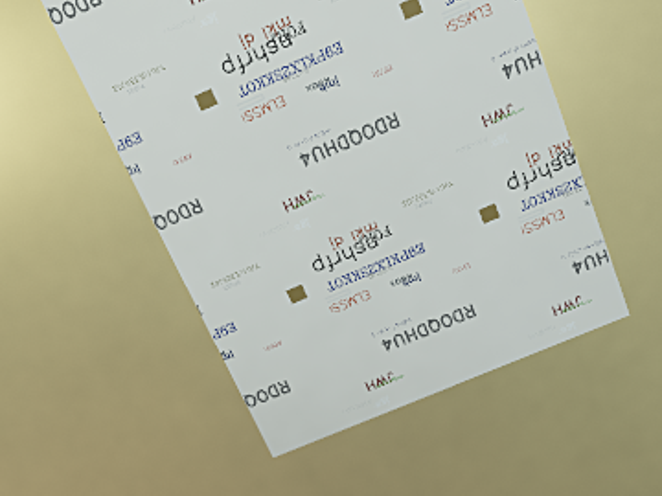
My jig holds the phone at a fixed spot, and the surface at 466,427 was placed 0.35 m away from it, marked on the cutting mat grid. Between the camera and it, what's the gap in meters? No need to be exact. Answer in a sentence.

The depth at the surface at 466,427 is 0.35 m.

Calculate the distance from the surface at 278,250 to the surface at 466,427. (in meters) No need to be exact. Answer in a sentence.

The direct distance between the surface at 278,250 and the surface at 466,427 works out to 0.14 m.

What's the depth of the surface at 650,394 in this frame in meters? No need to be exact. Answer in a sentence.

The z-distance from the camera to the surface at 650,394 is 0.35 m.

